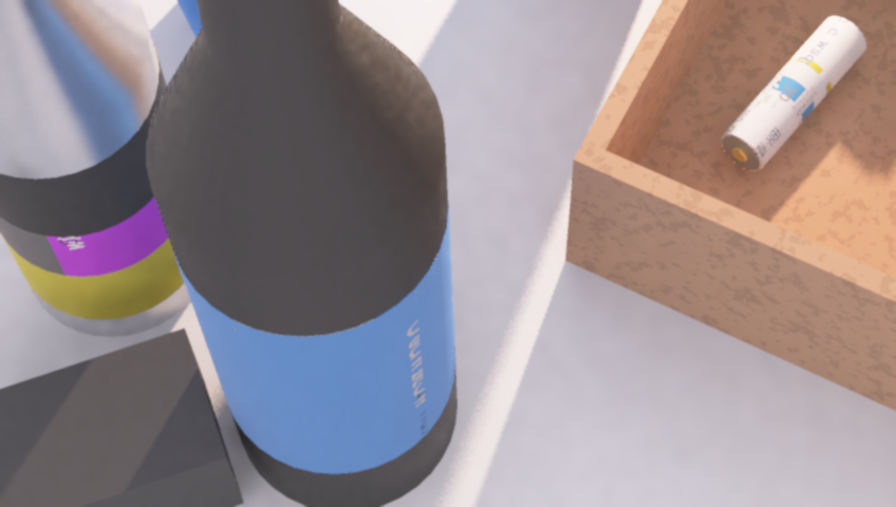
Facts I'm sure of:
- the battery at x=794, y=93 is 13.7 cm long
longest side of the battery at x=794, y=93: 13.7 cm
